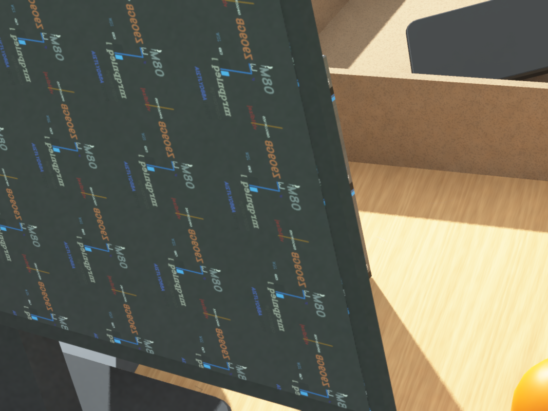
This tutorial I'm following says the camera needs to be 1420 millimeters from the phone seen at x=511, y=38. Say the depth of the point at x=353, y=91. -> about 1167 millimeters
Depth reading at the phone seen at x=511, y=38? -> about 1241 millimeters
